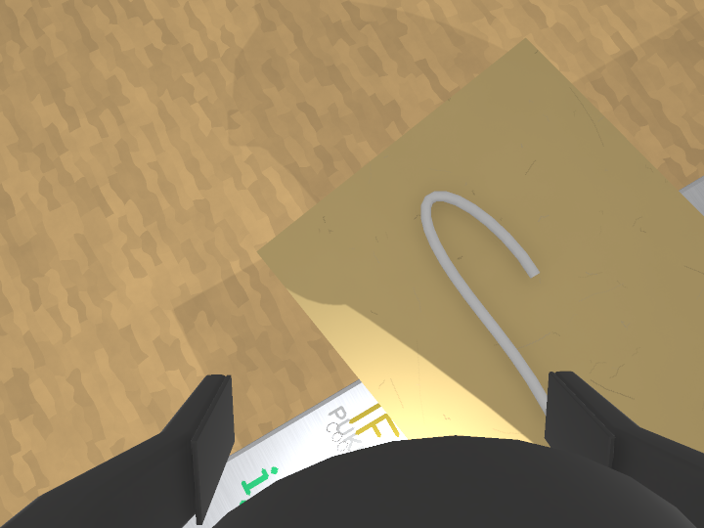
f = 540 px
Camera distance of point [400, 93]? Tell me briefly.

Relative to the camera, point [400, 93] sits at a depth of 105.3 centimetres.

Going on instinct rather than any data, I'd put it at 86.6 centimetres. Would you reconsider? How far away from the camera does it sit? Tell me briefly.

Along the camera's viewing axis, point [400, 93] is 105.3 centimetres out.

